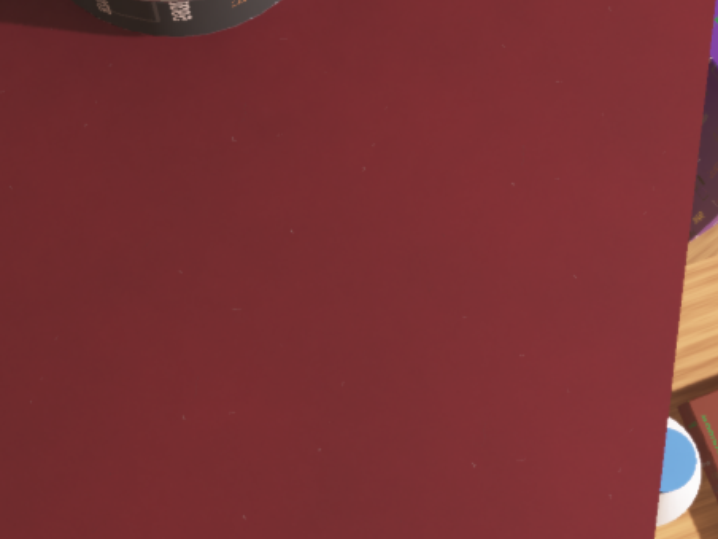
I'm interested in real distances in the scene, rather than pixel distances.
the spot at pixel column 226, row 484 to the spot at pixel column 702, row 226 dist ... 22.3 inches
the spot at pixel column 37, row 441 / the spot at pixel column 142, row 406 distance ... 1.1 inches
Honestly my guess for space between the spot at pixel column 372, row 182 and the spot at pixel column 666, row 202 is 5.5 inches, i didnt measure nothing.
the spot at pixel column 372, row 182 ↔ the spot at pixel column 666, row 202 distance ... 3 inches
